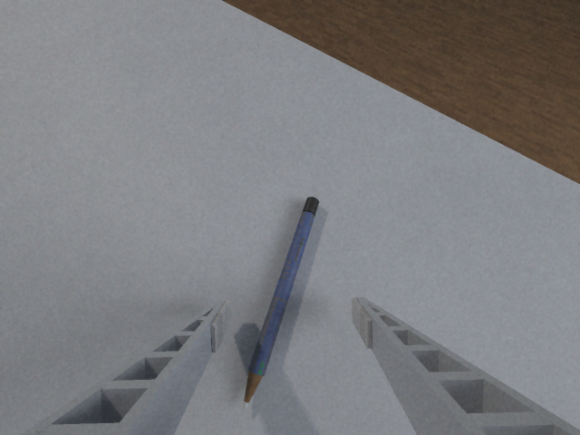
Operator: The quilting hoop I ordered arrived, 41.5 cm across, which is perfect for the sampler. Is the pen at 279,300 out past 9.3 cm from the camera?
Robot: yep
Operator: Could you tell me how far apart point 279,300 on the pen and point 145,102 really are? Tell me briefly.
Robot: Looks like 20 cm.
